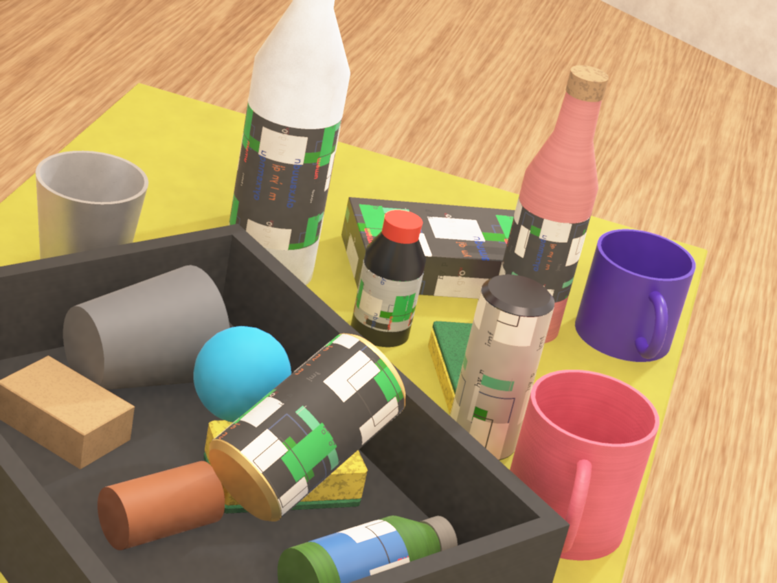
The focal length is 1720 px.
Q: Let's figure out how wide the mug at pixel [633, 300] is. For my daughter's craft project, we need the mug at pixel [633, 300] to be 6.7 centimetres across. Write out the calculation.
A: Depth ≈ 141.4 cm
Endpoints: (587, 281), (681, 309)
Apparent size = √((681 - 587)² + (309 - 281)²) = 98 px
Real size = depth · apparent size / focal length = 141.4 · 98 / 1720 = 8.1 cm
